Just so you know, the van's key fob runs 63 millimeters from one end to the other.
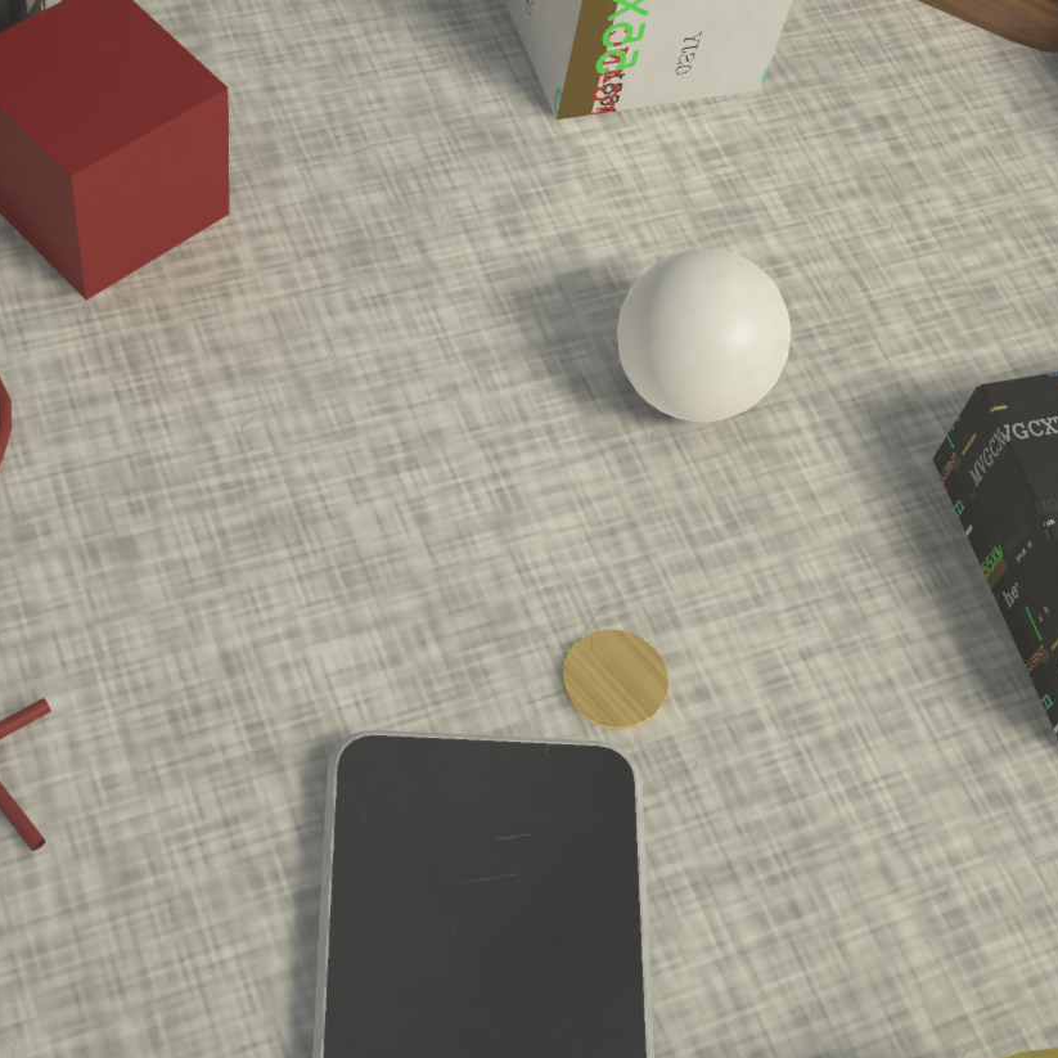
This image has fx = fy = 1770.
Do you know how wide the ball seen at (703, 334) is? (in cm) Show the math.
Distance from the camera ≈ 42.8 cm
Endpoints: (642, 396), (764, 273)
Size in pixels = √((764 − 642)² + (396 − 273)²) = 173 px
Real size = distance from the camera × size in pixels / focal length = 42.8 × 173 / 1770 = 4.2 cm
